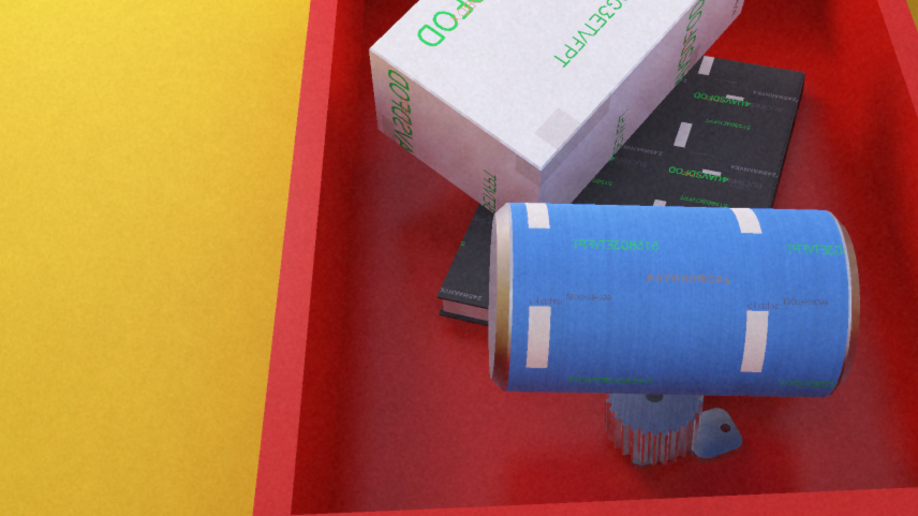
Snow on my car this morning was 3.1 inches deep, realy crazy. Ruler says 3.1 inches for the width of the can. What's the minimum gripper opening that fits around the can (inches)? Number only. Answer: 3.1
